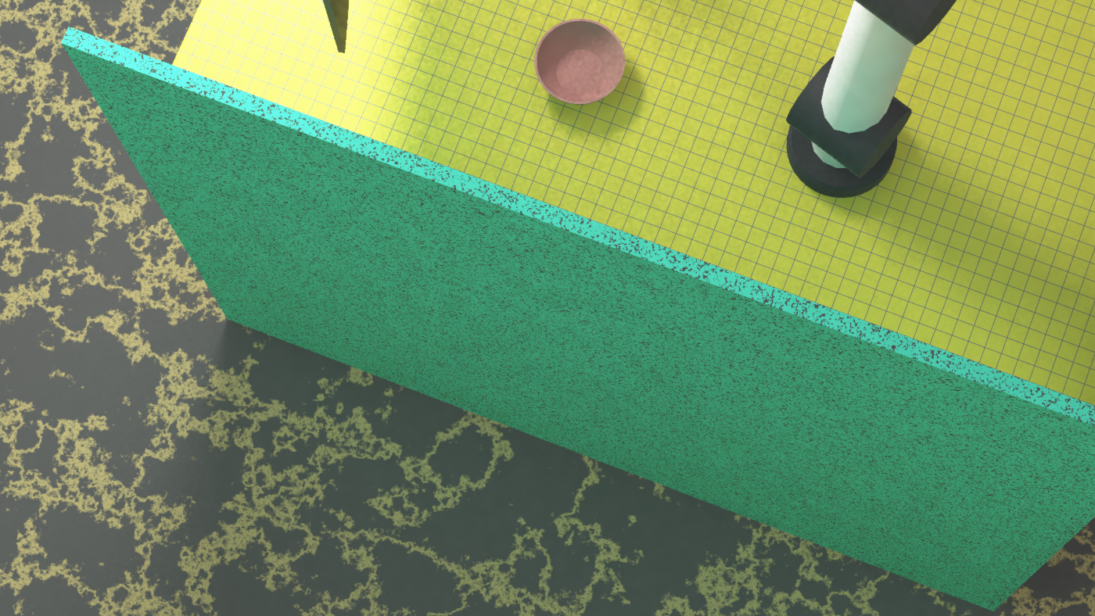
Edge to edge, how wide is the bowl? ~0.11 m
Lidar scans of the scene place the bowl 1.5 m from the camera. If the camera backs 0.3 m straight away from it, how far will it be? 1.8 m
